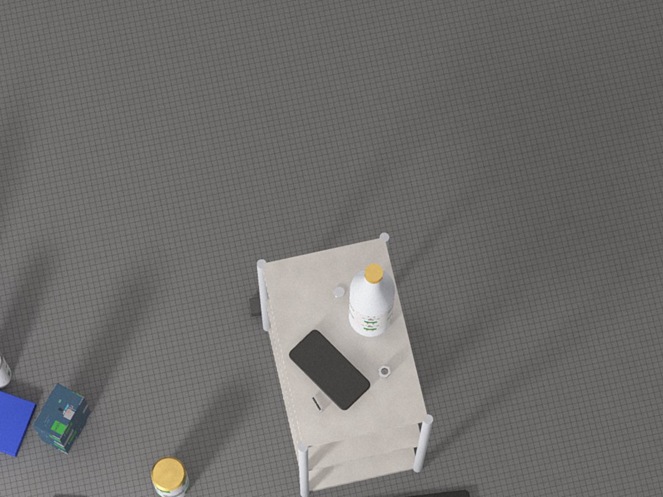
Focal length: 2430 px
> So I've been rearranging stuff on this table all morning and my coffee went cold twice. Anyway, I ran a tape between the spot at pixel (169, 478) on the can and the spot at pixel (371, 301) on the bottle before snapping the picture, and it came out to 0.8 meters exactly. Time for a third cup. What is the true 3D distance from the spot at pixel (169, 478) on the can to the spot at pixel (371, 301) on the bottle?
0.8 meters.
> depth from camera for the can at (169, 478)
About 5.14 meters.
